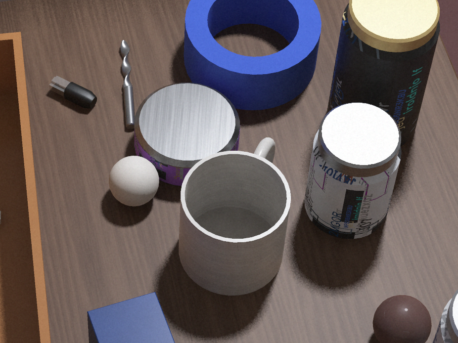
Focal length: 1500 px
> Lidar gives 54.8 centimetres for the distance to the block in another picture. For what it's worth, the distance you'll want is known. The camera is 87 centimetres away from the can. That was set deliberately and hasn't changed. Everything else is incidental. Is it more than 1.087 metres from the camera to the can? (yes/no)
no
